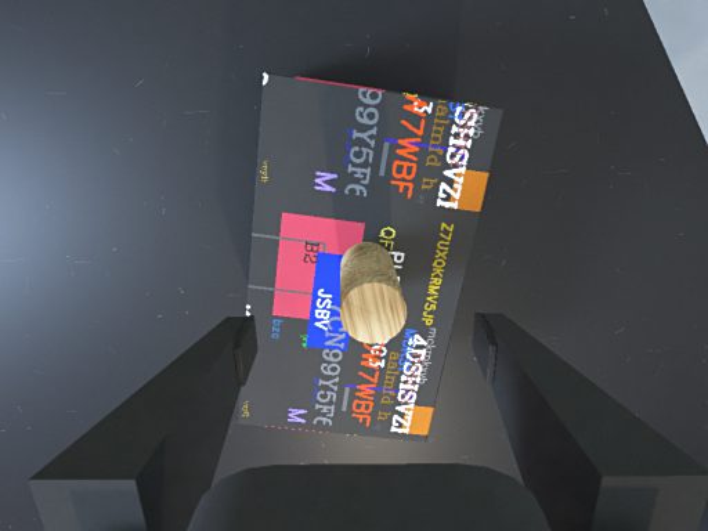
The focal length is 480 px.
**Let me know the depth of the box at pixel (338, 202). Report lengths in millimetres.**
About 212 mm.

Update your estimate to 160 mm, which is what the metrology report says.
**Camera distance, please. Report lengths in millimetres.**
160 mm.

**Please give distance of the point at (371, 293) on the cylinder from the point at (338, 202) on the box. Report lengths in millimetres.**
About 42 mm.

